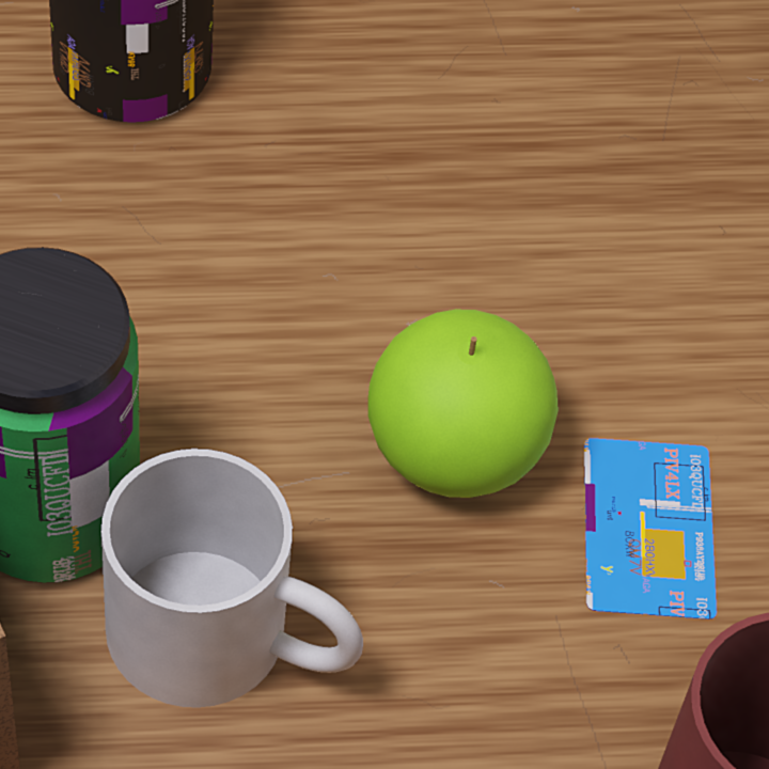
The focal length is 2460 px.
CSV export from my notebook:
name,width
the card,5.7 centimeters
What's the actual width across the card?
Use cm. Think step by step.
Real size = 5.7 cm (from the question)
There's nothing to calculate: the width is 5.7 cm.
